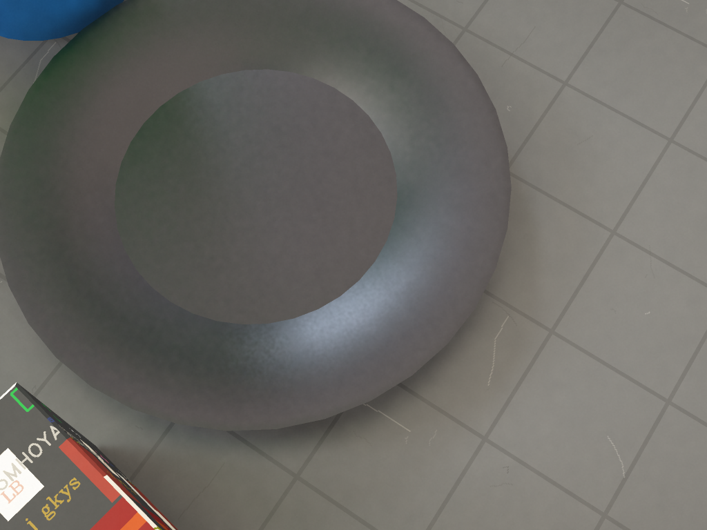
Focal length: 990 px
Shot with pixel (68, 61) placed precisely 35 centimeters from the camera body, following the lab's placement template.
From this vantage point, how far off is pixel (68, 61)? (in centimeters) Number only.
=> 35
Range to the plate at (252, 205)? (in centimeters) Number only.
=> 34
